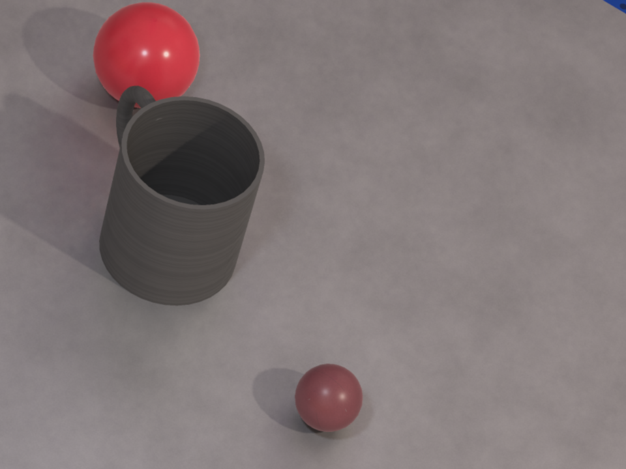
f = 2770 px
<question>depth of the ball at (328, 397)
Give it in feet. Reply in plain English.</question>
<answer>That's 5.2 feet.</answer>
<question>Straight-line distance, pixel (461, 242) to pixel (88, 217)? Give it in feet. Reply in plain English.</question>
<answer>Approximately 0.8 feet.</answer>
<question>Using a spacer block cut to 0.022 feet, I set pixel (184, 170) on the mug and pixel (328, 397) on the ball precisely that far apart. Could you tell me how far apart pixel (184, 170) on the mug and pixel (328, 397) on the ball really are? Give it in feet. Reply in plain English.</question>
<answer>It looks closer to 0.6 feet, so I'd double-check that 0.022 feet.</answer>
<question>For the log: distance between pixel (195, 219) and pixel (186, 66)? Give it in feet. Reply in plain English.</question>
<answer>Approximately 0.5 feet.</answer>
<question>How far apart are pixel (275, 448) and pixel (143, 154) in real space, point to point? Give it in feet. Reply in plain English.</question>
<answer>Somewhere around 0.6 feet.</answer>
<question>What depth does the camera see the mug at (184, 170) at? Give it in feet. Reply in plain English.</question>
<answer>Roughly 5.5 feet.</answer>
